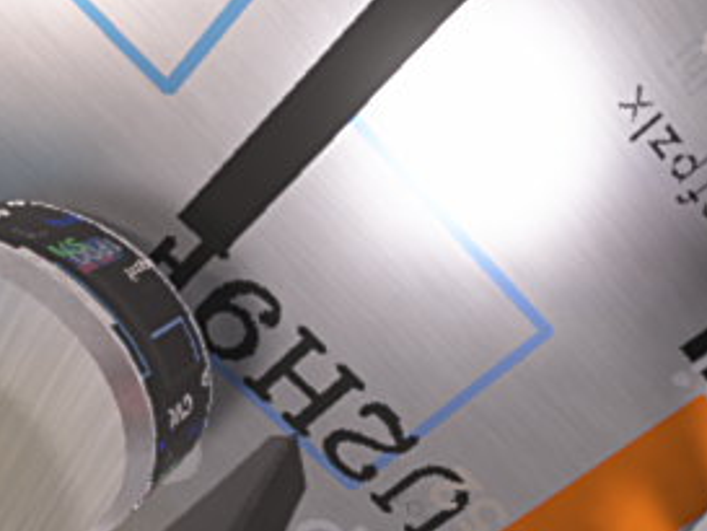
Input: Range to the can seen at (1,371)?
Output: 16.4 cm.
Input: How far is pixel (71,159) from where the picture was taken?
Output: 18.5 cm.
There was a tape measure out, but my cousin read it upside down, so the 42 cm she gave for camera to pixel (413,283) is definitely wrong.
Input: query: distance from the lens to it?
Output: 16.7 cm.
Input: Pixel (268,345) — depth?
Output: 18.4 cm.
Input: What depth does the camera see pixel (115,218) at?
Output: 18.7 cm.
